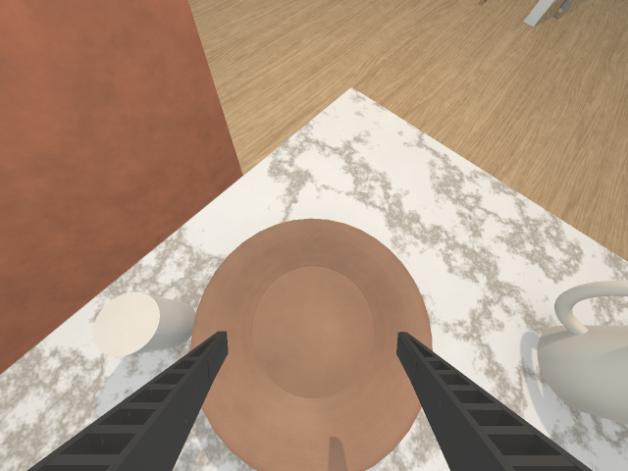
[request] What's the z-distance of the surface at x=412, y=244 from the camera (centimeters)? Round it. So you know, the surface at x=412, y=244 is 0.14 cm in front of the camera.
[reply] 0.14 cm can't be right. It looks like about 23 cm.
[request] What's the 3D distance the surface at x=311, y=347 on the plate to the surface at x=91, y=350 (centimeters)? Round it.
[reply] ~16 cm
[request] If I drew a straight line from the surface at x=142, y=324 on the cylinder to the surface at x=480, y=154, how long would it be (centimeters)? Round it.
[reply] ~151 cm
